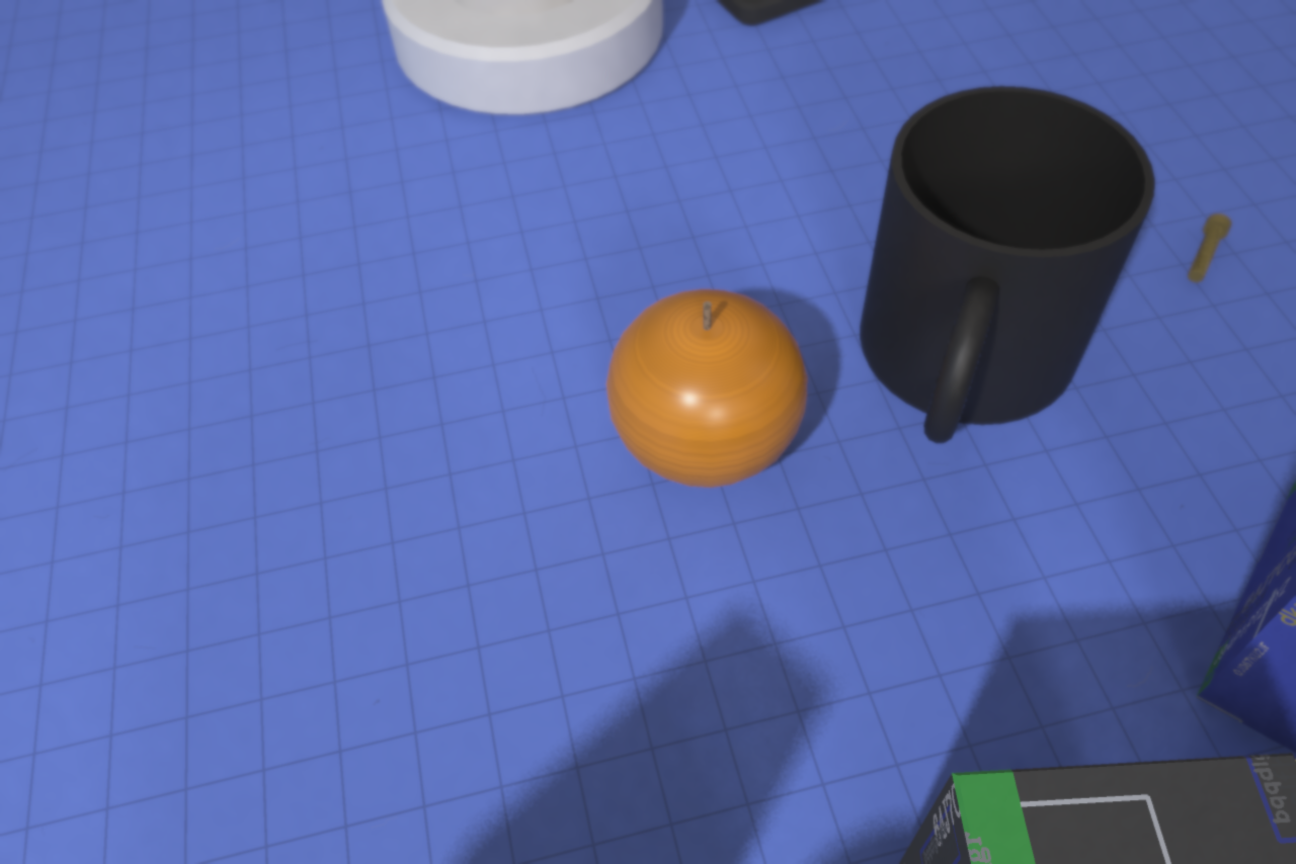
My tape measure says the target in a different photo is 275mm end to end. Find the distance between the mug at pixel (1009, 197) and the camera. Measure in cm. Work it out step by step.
Actual size: about 11.3 cm
Endpoints: (916, 408), (1058, 93)
Size in the image = sqrt((1058 - 916)^2 + (408 - 93)^2) = 346 px
Focal length: about 1080 px
Distance from the camera = focal length * actual size / size in the image = 1080 * 11.3 / 346 = 35.3 cm
